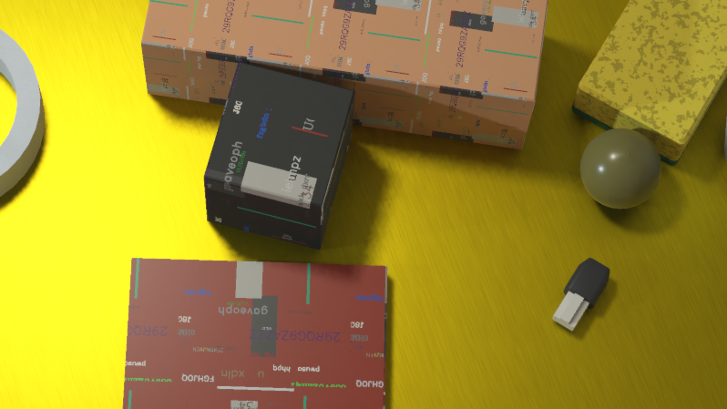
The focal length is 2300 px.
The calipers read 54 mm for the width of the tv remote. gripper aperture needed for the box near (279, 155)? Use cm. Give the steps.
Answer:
Depth ≈ 109.8 cm
Opposite edges: (215, 138), (341, 171)
Size in pixels = √((341 - 215)² + (171 - 138)²) = 130 px
Physical size = depth × size in pixels / focal length = 109.8 × 130 / 2300 = 6.2 cm
